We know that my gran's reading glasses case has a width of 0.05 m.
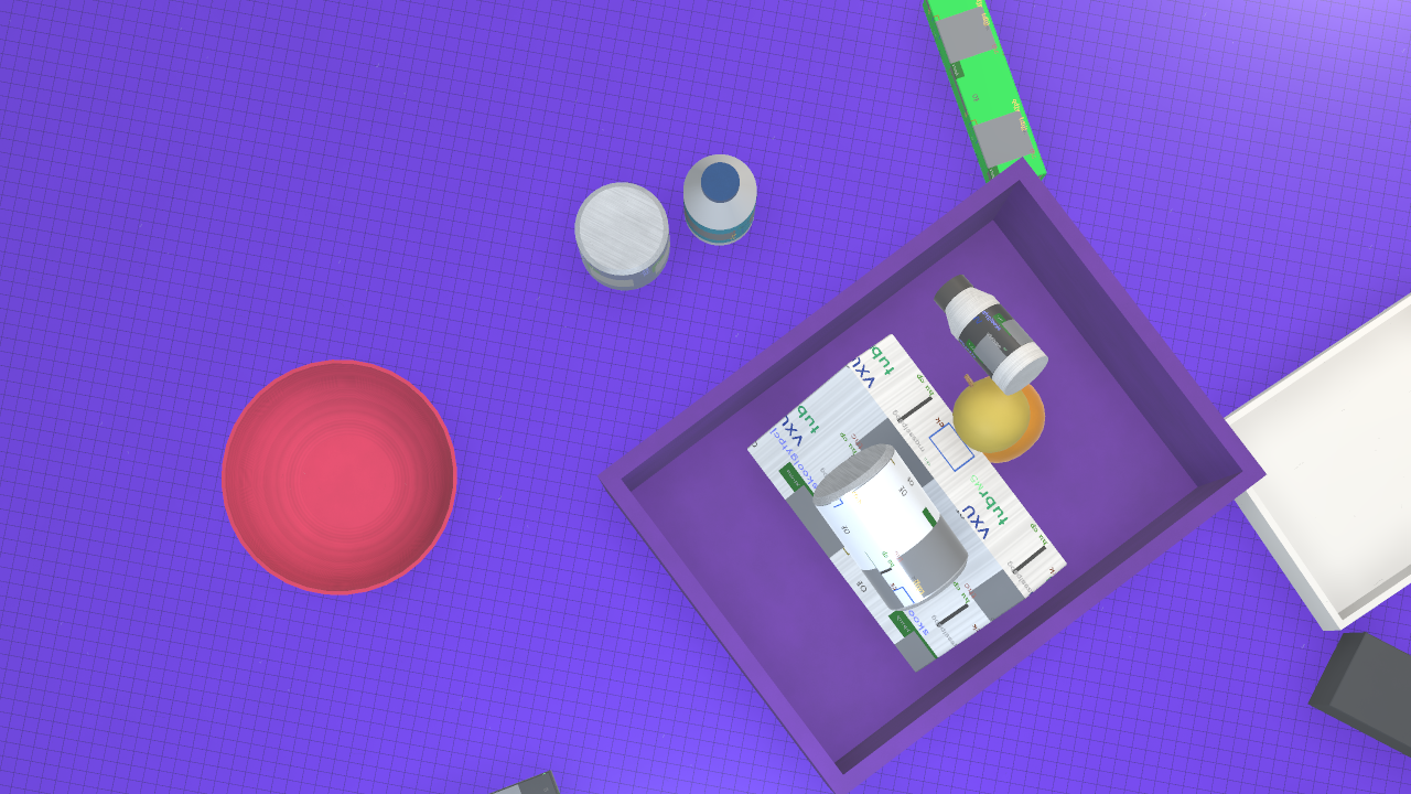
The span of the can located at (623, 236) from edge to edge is 0.07 m.
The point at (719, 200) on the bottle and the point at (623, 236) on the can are 0.09 m apart.
